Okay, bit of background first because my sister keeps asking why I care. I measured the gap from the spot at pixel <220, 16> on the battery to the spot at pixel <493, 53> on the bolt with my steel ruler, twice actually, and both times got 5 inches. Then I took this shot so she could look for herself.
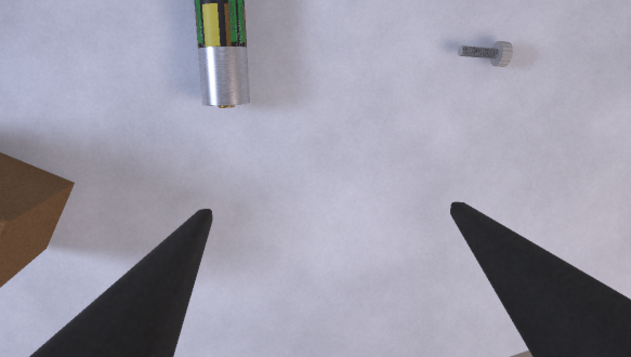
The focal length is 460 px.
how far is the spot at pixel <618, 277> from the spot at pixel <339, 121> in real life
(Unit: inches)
7.3 inches
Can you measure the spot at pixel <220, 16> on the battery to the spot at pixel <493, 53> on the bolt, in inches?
5 inches
